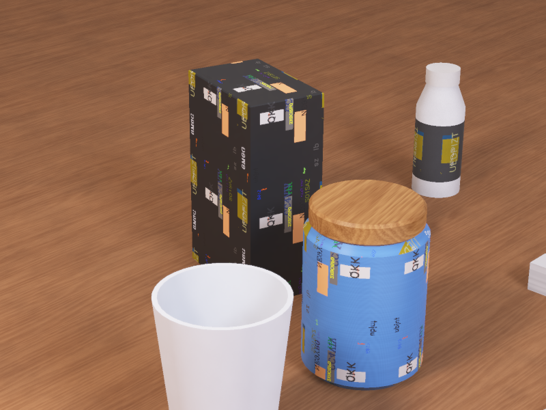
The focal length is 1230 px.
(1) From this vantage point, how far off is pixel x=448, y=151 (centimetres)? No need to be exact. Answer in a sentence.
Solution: The depth of pixel x=448, y=151 is 108 cm.
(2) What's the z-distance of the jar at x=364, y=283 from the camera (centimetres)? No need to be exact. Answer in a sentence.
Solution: Measured from the camera, the jar at x=364, y=283 is 77 cm away.
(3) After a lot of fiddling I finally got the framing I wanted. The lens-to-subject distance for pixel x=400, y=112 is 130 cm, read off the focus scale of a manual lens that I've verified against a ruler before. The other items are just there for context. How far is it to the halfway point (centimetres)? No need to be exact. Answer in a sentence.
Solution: That comes to 65 cm.
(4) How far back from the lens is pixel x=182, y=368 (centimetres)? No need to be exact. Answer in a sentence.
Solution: In camera coordinates, pixel x=182, y=368 has a depth of 67 cm.
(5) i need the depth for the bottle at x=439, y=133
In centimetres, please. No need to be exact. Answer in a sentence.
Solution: The bottle at x=439, y=133 is at a depth of 107 cm.
